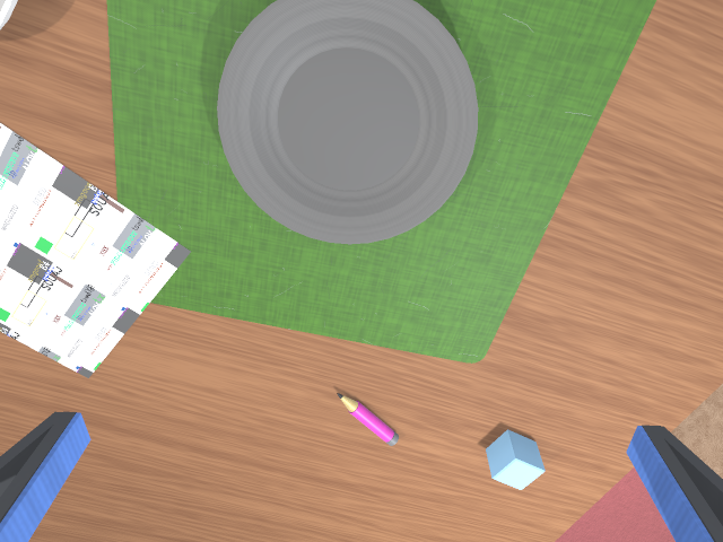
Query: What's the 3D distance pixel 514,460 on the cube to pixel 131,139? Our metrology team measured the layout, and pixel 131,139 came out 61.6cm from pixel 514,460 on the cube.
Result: A string stretched from pixel 514,460 on the cube to pixel 131,139 would measure 61.6cm.
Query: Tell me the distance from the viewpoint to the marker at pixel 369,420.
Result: The depth of the marker at pixel 369,420 is 68.3cm.
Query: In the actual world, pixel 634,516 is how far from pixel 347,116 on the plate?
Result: The straight-line distance between pixel 347,116 on the plate and pixel 634,516 is 259.1cm.
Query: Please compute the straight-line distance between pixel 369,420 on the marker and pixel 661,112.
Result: As the crow flies, pixel 369,420 on the marker to pixel 661,112 is 50.3cm.
